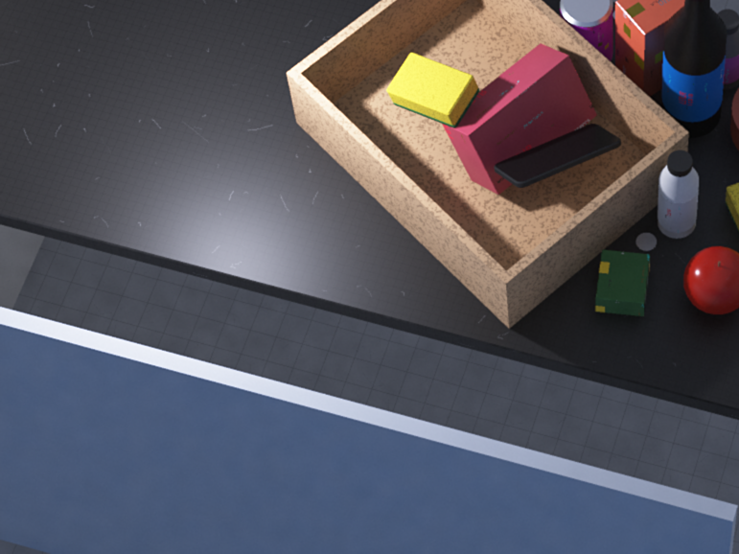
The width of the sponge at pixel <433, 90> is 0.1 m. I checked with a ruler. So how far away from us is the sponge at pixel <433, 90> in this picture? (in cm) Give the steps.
True size ≈ 10.0 cm (your figure)
Opposite edges: (423, 115), (443, 64)
Size in the image = sqrt((443 - 423)^2 + (115 - 64)^2) = 55 px
Focal length ≈ 2600 px
Depth = focal length * true size / size in the image = 2600 * 10.0 / 55 = 472.7 cm
